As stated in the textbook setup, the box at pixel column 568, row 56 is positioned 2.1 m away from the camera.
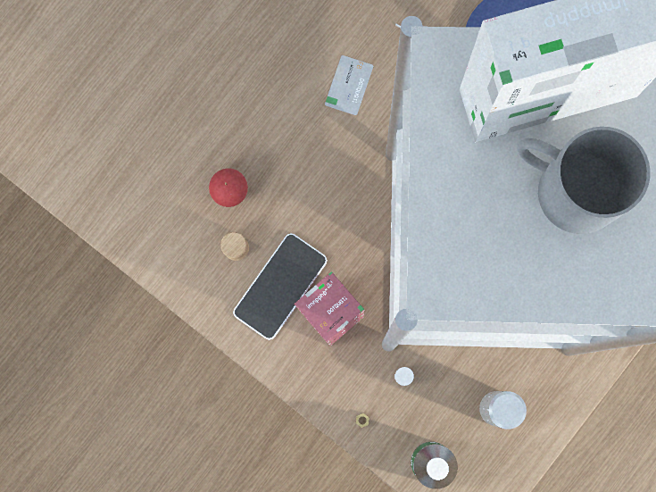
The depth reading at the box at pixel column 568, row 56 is 2.1 m.
